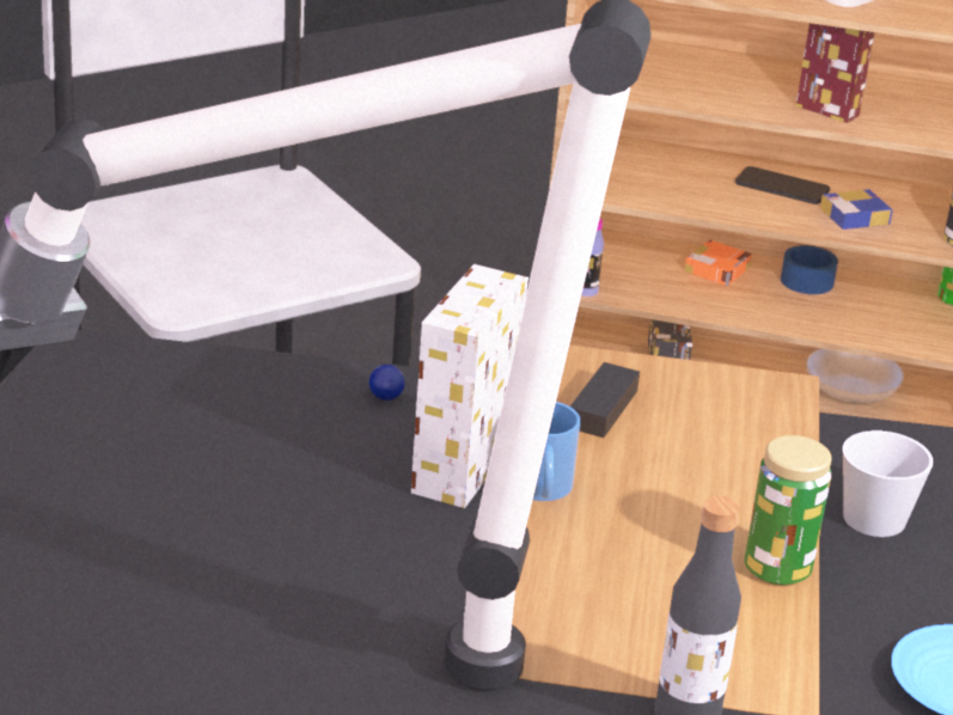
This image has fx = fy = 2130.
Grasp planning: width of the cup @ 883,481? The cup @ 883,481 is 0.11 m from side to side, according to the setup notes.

0.11 m

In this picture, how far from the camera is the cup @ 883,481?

2.97 m

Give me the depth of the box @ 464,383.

2.93 m

